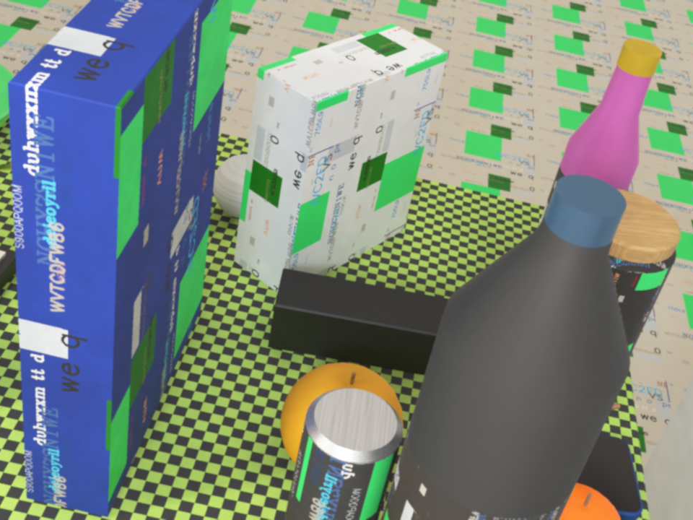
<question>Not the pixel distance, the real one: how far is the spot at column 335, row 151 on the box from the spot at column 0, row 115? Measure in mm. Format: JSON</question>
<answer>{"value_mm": 355}</answer>
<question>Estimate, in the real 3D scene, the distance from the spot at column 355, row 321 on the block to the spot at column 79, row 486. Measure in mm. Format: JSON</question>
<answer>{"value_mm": 232}</answer>
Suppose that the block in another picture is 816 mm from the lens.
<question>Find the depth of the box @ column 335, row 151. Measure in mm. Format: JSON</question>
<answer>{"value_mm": 740}</answer>
